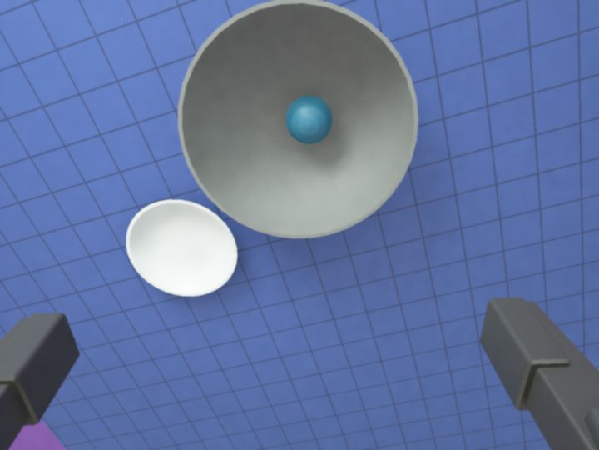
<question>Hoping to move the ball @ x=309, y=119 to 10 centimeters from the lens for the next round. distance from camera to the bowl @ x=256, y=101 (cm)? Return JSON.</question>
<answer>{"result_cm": 37.6}</answer>
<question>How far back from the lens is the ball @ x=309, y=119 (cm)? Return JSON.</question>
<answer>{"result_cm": 34.3}</answer>
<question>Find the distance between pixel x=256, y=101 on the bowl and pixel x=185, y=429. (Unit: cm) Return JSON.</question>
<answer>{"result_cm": 45}</answer>
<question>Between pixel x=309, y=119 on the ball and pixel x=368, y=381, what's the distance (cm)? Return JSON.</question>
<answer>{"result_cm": 34.2}</answer>
